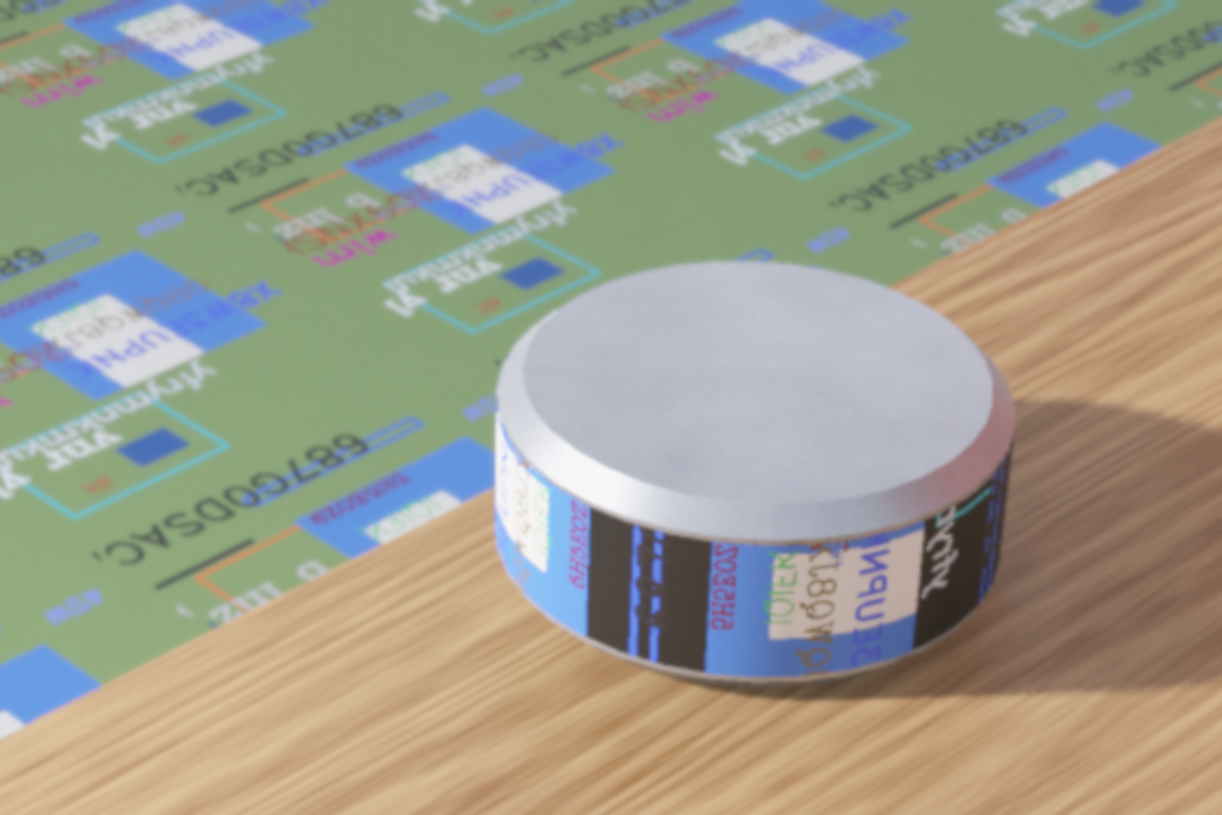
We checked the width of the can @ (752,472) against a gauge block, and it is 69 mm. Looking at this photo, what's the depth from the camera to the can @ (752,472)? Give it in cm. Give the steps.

Real size = 6.9 cm (given)
Edges: (495, 467), (1008, 481)
Apparent size = √((1008 - 495)² + (481 - 467)²) = 513 px
Focal length ≈ 3280 px
Distance from the camera = focal length × real size / apparent size = 3280 × 6.9 / 513 = 44.1 cm
